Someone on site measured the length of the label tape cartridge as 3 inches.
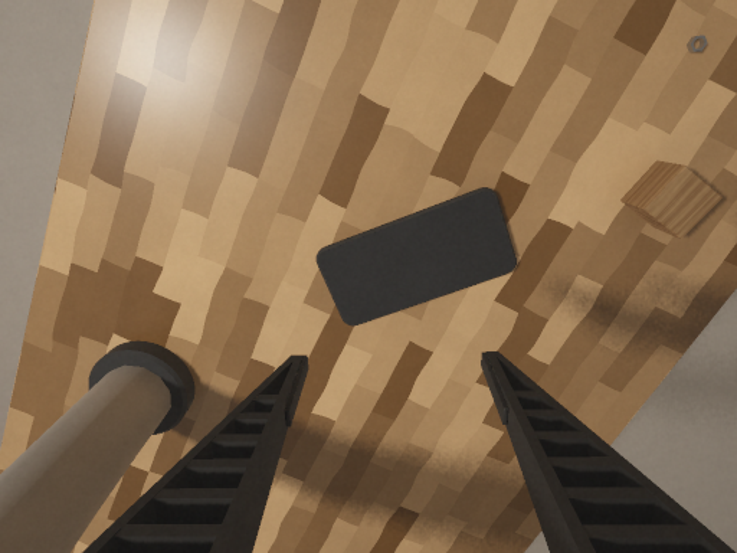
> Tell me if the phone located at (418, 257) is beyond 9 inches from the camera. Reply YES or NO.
YES
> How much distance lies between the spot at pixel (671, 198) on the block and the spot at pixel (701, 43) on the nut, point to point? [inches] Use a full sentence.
Measured in 3D, the distance from the spot at pixel (671, 198) on the block to the spot at pixel (701, 43) on the nut is 4 inches.
